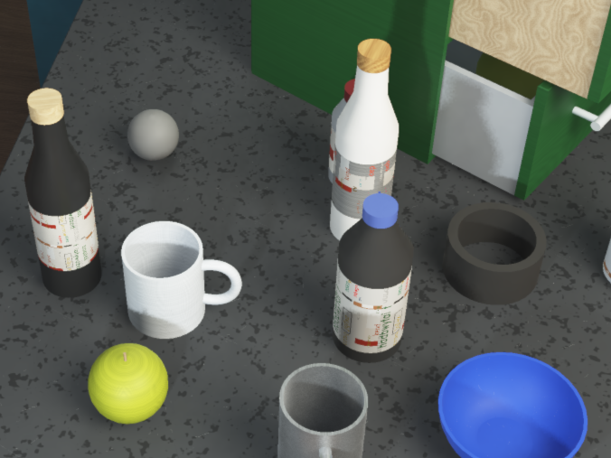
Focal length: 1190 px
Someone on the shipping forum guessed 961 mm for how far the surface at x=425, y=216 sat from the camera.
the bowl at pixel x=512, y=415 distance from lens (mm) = 1089
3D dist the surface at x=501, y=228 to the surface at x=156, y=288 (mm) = 366
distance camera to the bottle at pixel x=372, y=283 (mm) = 1050
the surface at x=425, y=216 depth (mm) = 1268
